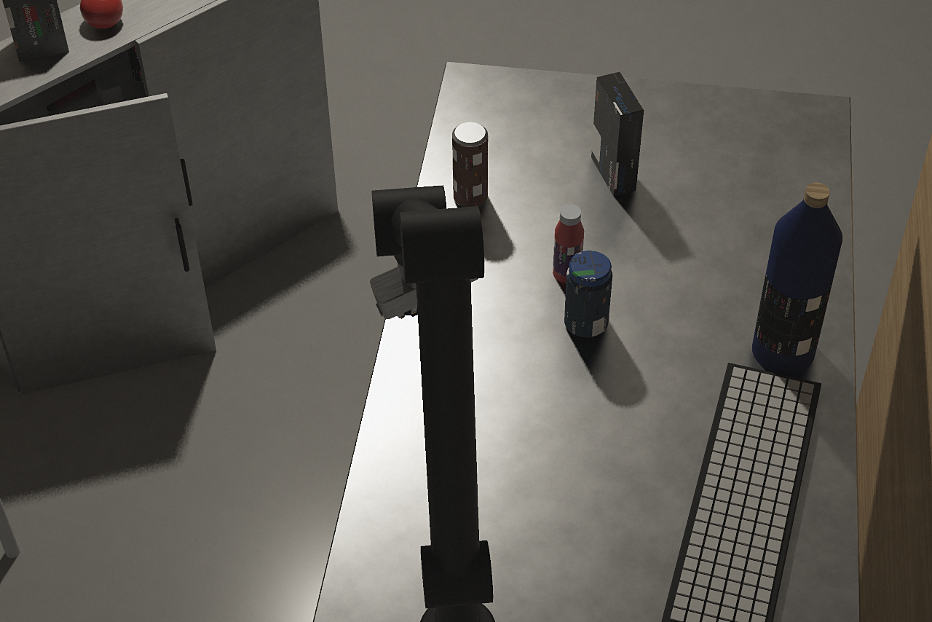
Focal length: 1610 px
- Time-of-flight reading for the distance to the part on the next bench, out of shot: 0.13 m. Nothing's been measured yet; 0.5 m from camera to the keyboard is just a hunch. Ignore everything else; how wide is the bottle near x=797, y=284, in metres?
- approximately 0.09 m
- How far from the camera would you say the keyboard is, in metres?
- approximately 2.08 m
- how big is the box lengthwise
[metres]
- approximately 0.19 m
